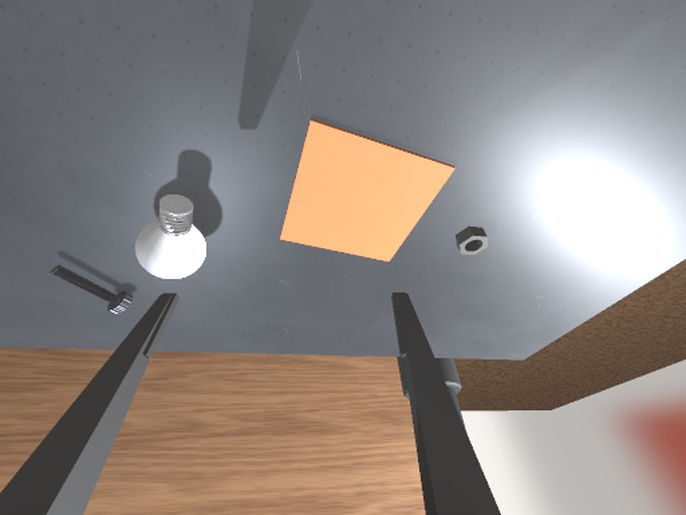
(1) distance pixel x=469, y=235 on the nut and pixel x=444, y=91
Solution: 9.9 cm
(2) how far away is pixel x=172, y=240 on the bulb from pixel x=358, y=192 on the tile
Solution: 11.3 cm
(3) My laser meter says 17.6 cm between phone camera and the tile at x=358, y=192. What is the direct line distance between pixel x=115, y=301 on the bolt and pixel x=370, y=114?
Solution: 24.8 cm
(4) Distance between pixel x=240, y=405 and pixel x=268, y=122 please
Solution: 58.6 cm
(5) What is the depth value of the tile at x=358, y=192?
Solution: 17.6 cm
